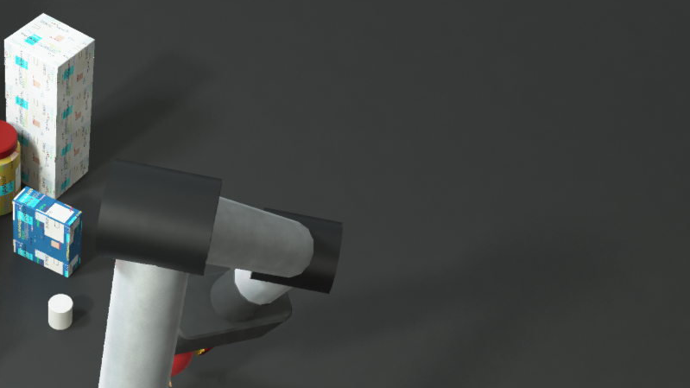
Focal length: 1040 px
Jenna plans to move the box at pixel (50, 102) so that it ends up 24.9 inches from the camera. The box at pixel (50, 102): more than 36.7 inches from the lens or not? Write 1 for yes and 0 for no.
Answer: 1
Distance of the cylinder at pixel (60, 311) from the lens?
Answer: 44.8 inches
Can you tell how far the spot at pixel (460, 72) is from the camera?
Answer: 65.8 inches
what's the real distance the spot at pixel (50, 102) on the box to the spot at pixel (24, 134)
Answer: 3.3 inches
